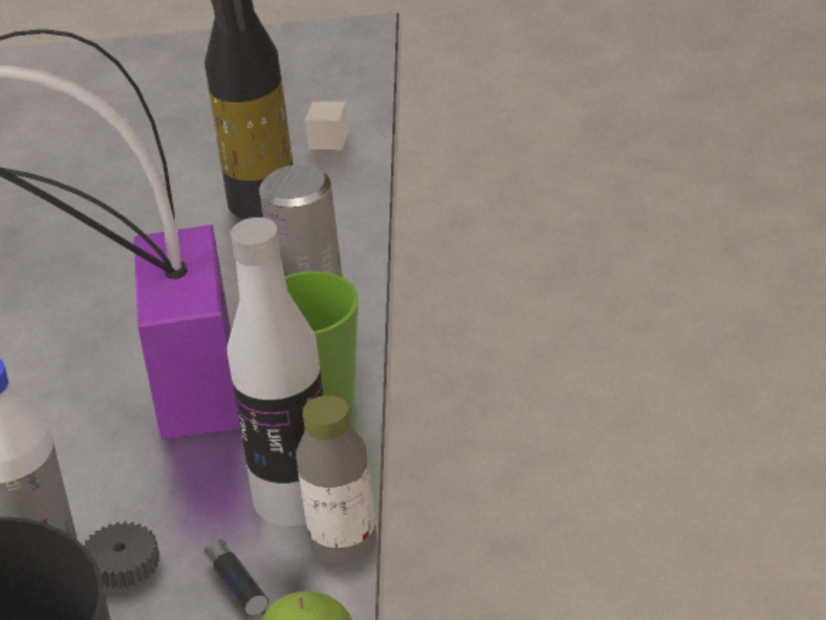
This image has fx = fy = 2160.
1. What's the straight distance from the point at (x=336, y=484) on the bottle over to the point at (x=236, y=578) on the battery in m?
0.09
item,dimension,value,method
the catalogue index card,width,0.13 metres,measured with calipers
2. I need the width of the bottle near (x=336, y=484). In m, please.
0.05
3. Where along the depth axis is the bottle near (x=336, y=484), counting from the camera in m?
1.43
